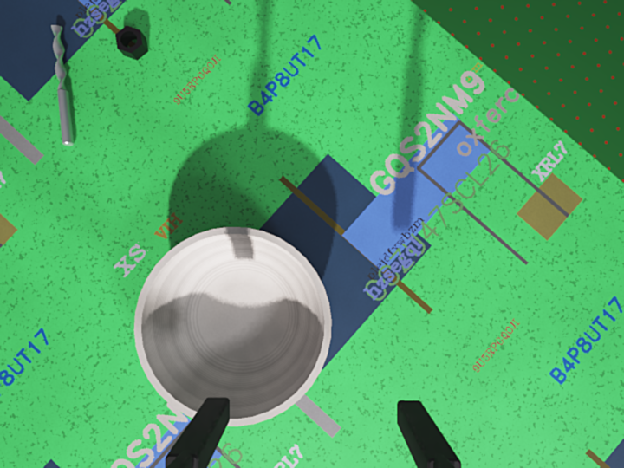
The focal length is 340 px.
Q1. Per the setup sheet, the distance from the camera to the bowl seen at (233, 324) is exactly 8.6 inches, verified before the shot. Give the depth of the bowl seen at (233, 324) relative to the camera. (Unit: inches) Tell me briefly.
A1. It's 8.6 inches.

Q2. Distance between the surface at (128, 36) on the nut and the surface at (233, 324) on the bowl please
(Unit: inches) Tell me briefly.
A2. It comes to 8 inches.

